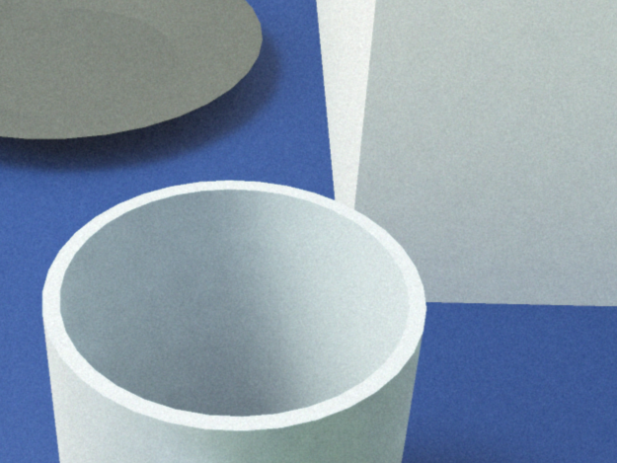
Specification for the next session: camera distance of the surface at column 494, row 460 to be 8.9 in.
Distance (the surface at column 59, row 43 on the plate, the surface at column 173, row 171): 3.8 in
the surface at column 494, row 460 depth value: 11.6 in
